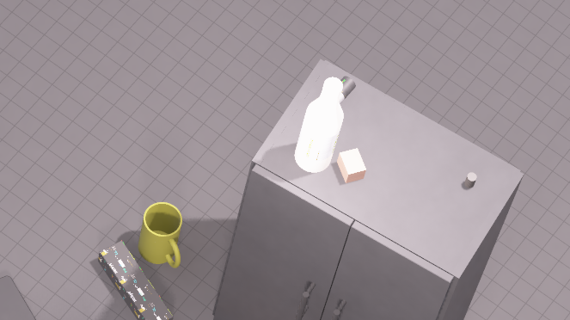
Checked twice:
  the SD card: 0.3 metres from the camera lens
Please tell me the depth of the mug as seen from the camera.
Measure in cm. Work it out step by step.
Real size ≈ 6.9 cm
Opposite edges: (140, 233), (179, 235)
Size in the image = √((179 − 140)² + (235 − 233)²) = 39 px
Focal length ≈ 3240 px
Distance = focal length × real size / size in the image = 3240 × 6.9 / 39 = 573.2 cm
